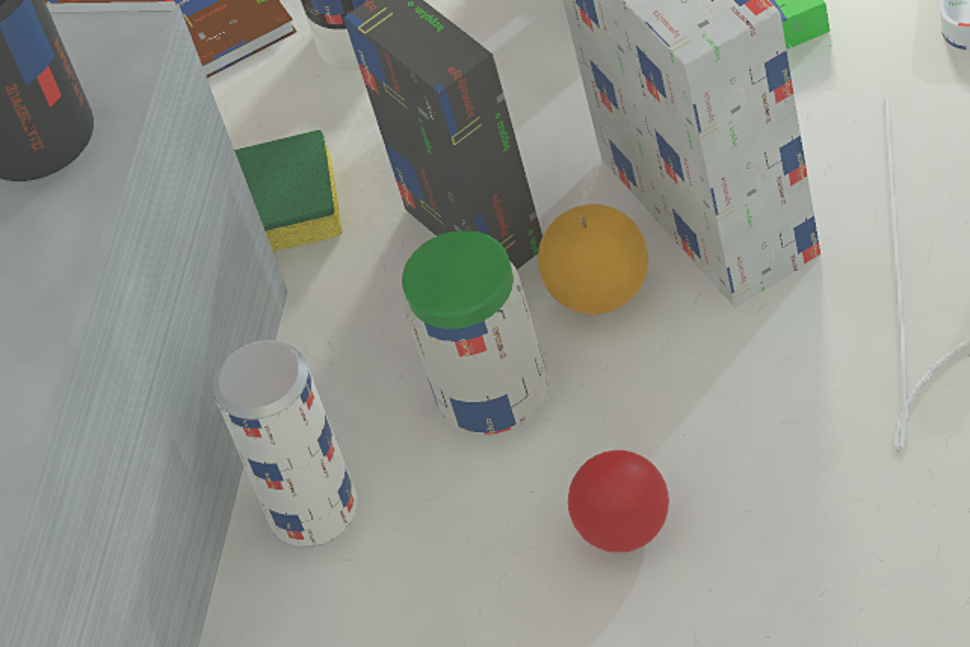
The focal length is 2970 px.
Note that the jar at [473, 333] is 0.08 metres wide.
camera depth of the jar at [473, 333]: 2.02 metres
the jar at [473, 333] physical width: 0.08 metres
